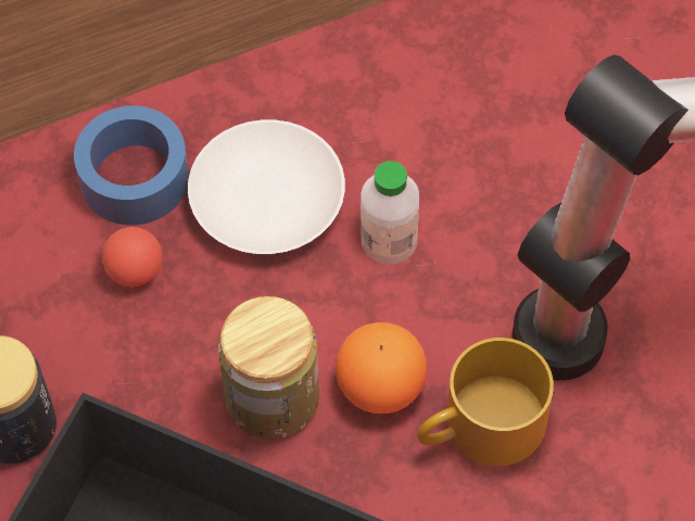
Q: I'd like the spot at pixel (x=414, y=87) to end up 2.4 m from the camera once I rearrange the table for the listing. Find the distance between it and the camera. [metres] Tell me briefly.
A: The spot at pixel (x=414, y=87) has a depth from the camera of 1.97 m.
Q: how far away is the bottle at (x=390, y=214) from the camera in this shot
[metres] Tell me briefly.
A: The bottle at (x=390, y=214) sits 1.8 m from the camera.
